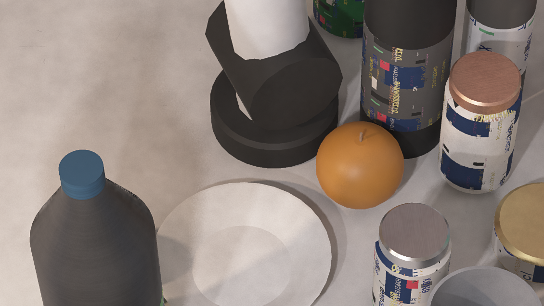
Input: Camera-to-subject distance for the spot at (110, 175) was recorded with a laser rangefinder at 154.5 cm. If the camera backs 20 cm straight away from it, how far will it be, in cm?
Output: 174.5 cm
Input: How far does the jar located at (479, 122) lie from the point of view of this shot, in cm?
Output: 143.9 cm
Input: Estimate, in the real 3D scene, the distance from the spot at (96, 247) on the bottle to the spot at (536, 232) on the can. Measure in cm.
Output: 43.4 cm
